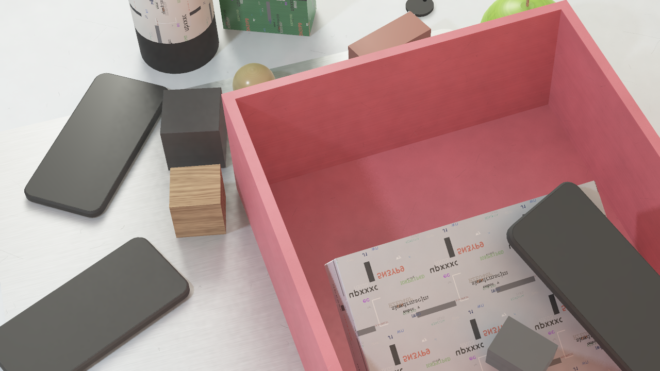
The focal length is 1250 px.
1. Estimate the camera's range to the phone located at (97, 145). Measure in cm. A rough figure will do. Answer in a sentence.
Measured from the camera, the phone located at (97, 145) is 111 centimetres away.
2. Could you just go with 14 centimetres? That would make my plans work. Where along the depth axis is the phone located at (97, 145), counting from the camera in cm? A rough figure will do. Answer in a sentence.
The phone located at (97, 145) is at a depth of 111 centimetres.
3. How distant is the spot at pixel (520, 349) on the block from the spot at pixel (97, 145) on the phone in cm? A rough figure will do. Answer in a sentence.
Measured point to point, the spot at pixel (97, 145) on the phone and the spot at pixel (520, 349) on the block are 46 centimetres apart.
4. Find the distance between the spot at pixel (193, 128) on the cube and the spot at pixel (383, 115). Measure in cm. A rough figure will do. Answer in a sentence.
The spot at pixel (193, 128) on the cube and the spot at pixel (383, 115) are 16 centimetres apart.
